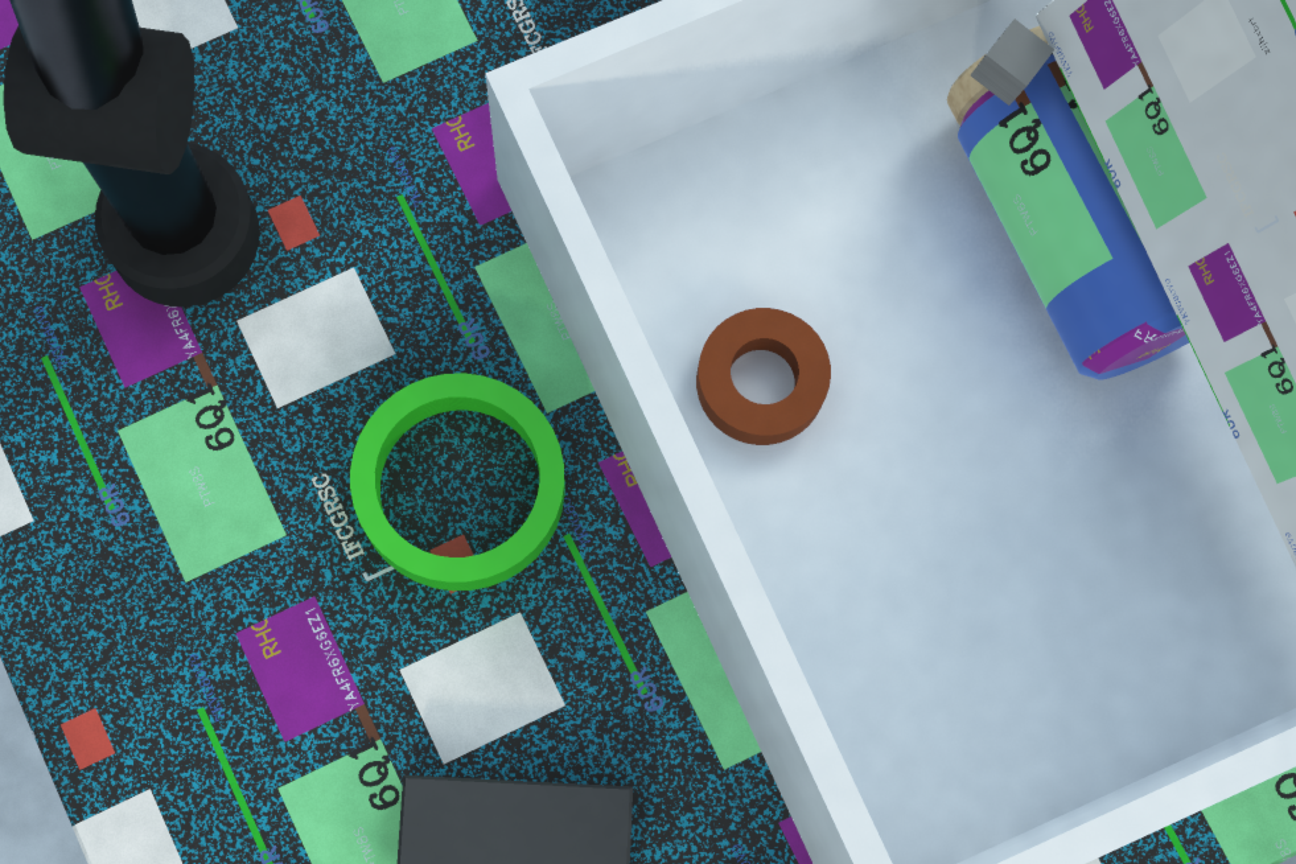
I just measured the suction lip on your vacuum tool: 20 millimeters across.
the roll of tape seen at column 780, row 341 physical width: 61 millimeters
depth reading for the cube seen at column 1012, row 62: 828 millimeters
